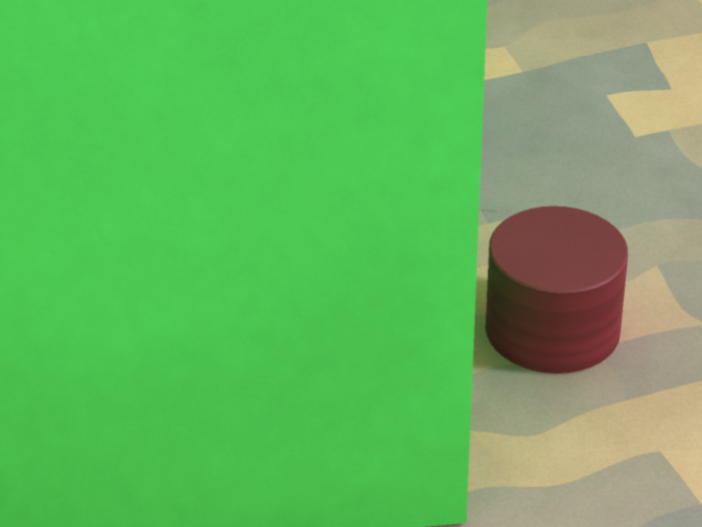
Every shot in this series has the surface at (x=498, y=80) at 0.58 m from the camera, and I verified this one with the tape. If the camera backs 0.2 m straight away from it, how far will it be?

0.78 m

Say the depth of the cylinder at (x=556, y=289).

Around 0.469 m

